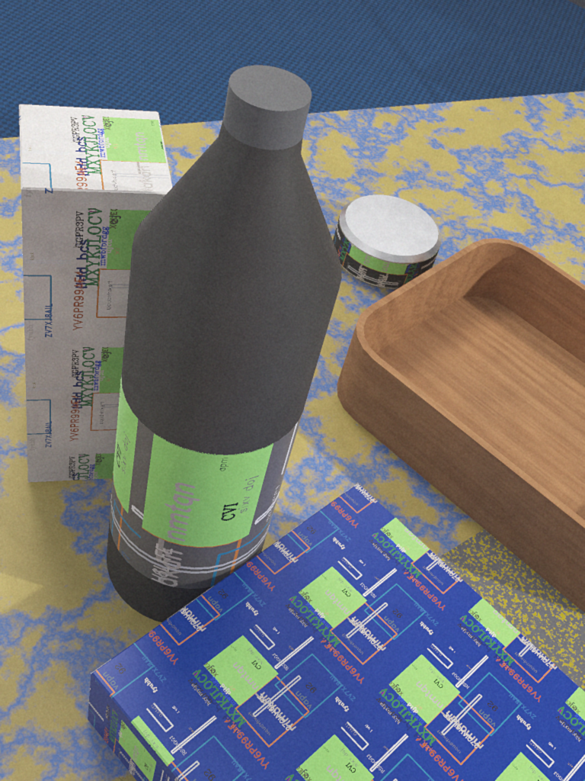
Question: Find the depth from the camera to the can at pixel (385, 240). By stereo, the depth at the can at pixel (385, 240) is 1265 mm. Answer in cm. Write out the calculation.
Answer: Distance from the camera ≈ 126.5 cm (your figure)
There's nothing to calculate: the depth is 126.5 cm.
